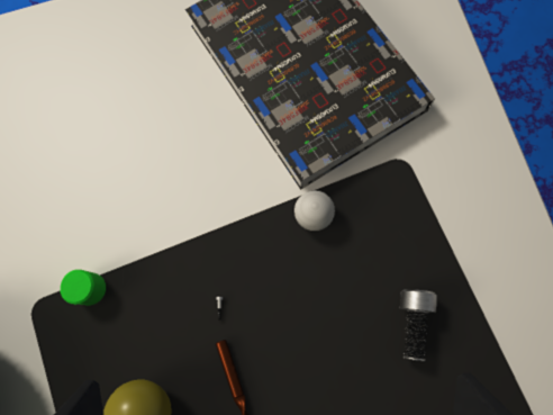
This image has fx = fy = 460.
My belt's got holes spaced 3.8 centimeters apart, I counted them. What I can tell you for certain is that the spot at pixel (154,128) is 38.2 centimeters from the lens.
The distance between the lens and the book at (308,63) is 36.4 centimeters.
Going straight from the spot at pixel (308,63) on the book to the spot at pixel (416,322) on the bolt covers 21 centimeters.
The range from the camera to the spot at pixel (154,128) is 38.2 centimeters.
